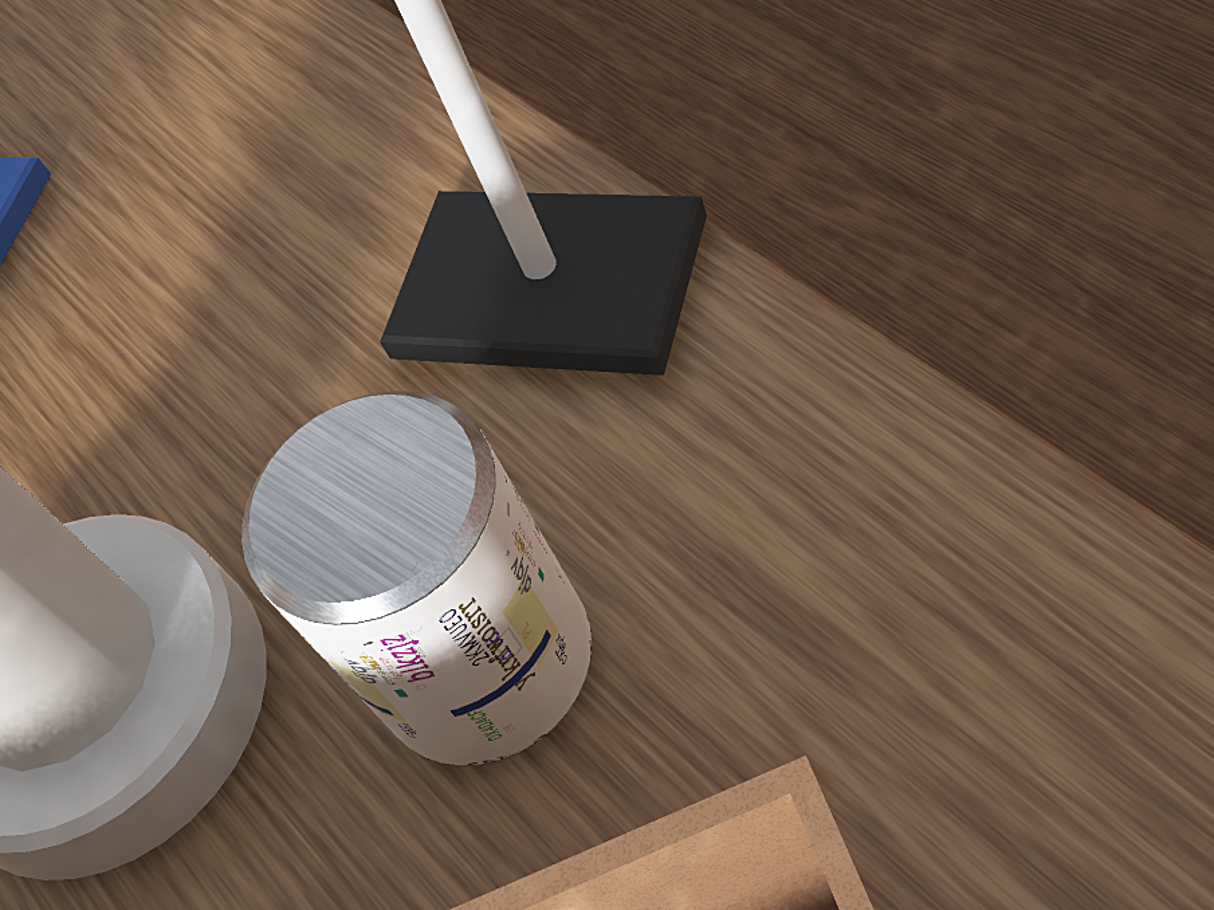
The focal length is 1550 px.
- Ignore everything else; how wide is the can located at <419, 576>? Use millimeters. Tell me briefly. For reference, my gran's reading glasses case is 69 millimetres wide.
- Probably around 71 mm.
